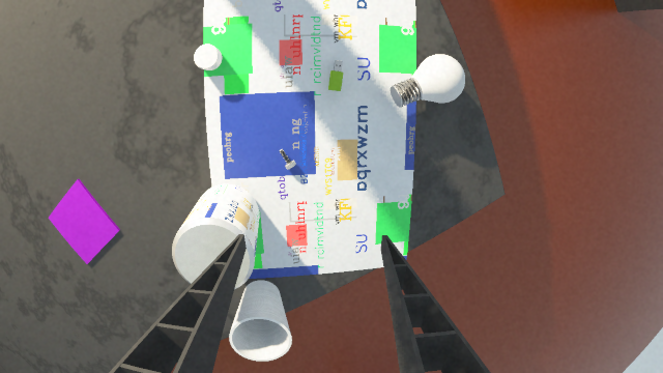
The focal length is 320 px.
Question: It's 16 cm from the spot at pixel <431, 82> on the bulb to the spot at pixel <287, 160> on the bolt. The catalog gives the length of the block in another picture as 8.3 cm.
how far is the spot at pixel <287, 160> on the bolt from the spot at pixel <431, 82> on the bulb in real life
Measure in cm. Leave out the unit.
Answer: 16

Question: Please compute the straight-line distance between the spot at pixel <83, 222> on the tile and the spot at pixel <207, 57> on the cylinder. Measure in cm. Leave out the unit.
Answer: 24.3

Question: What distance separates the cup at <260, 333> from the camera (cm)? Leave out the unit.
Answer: 33.3

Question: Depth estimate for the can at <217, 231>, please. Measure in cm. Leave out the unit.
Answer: 23.1

